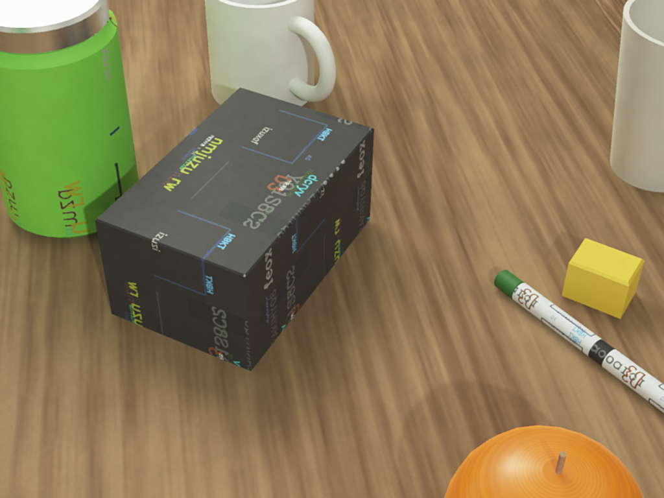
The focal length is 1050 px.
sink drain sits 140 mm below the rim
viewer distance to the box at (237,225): 495 mm
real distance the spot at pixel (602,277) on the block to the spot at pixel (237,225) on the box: 186 mm
